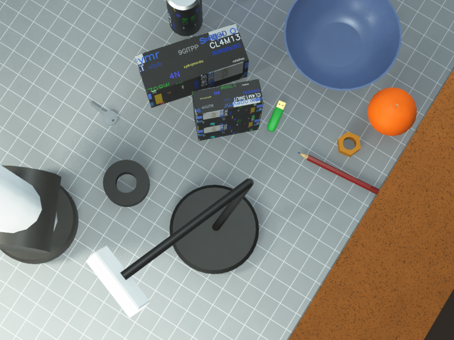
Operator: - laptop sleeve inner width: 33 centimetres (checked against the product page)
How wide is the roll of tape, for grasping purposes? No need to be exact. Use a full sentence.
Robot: For the roll of tape, the width is 7 centimetres.
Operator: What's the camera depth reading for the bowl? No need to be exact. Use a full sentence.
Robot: Seen from the camera, the bowl lies at a depth of 161 centimetres.
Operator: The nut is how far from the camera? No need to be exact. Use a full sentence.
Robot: The camera is separated from the nut by 157 centimetres.
